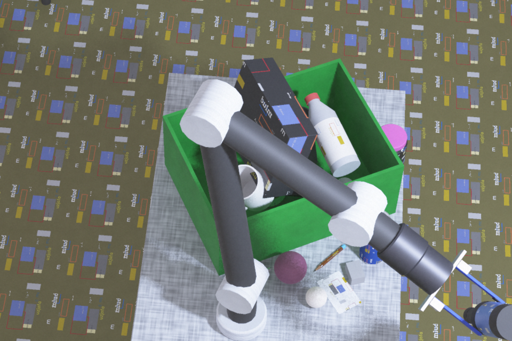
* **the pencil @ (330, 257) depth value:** 2.99 m
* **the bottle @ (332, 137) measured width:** 0.06 m
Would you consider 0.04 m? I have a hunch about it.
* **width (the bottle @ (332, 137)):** 0.06 m
